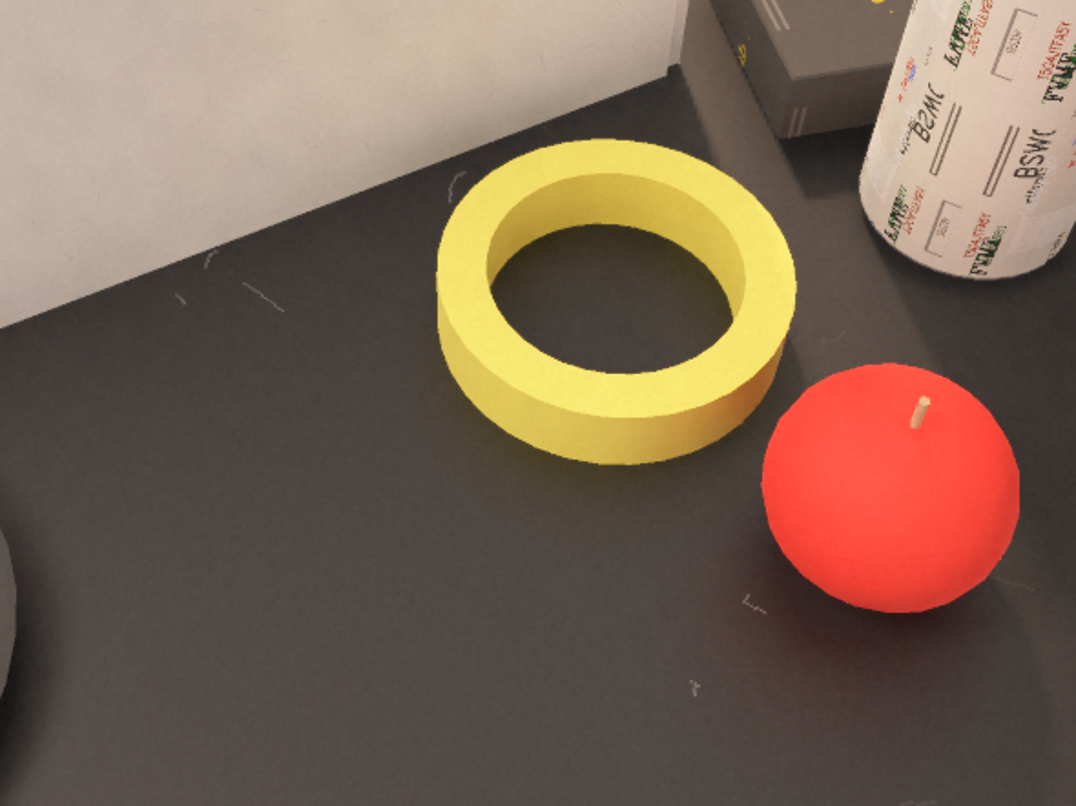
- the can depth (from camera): 39.9 centimeters
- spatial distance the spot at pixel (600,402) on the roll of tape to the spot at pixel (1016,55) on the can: 14.3 centimeters
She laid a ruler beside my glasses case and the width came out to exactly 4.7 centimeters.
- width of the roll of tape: 10.2 centimeters
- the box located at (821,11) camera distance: 50.8 centimeters
